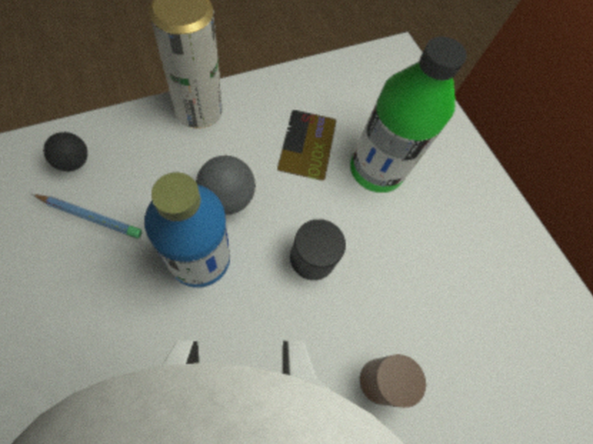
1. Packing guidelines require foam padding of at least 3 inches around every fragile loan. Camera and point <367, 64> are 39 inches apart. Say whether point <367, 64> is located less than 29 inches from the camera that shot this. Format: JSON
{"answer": false}
